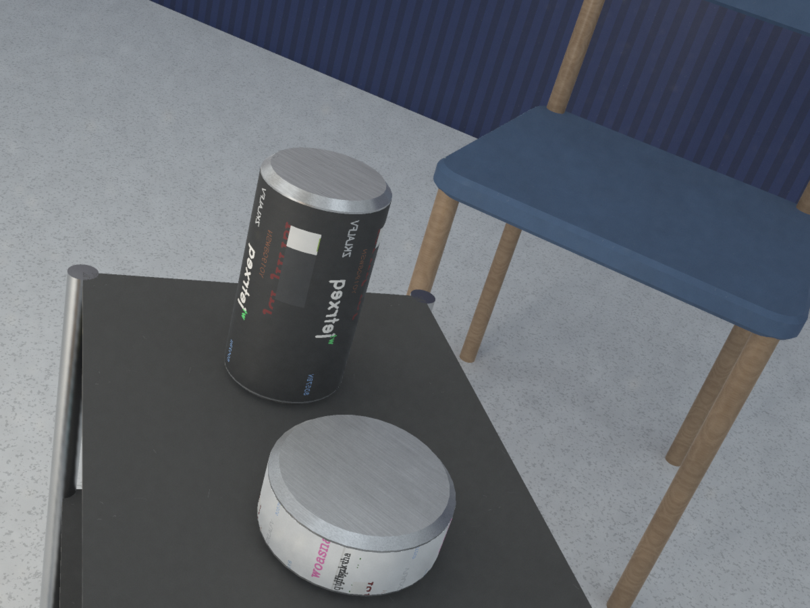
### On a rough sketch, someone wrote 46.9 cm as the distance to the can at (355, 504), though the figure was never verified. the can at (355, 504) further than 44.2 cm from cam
No

